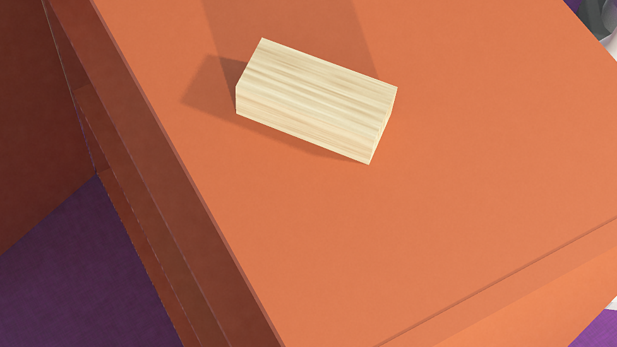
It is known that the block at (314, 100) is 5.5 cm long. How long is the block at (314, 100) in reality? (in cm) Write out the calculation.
Actual size = 5.5 cm (from the question)
No estimate is needed, so the answer is 5.5 cm.
